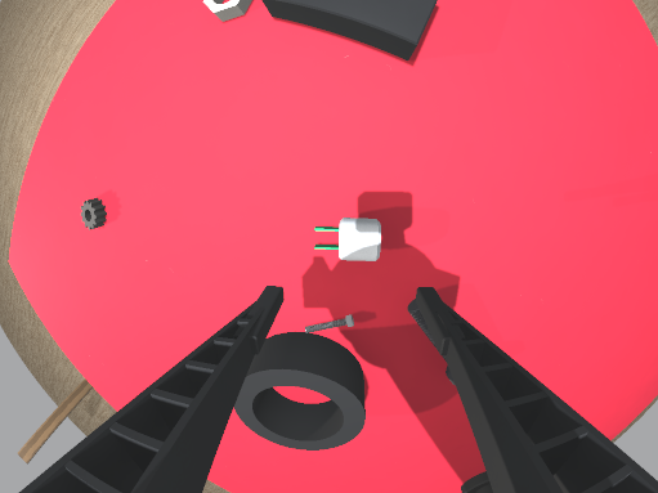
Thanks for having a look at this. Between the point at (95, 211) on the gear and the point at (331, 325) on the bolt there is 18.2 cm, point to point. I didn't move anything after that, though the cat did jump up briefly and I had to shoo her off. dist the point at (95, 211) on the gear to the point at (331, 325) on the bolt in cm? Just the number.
18.2
